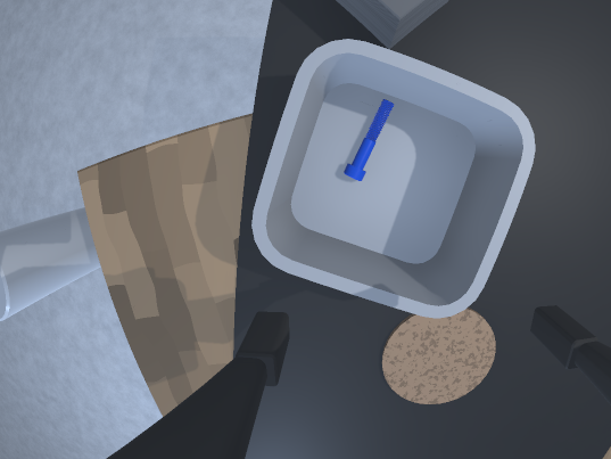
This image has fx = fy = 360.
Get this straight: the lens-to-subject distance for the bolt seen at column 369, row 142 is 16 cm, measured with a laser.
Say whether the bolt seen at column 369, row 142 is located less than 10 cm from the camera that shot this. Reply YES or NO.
NO

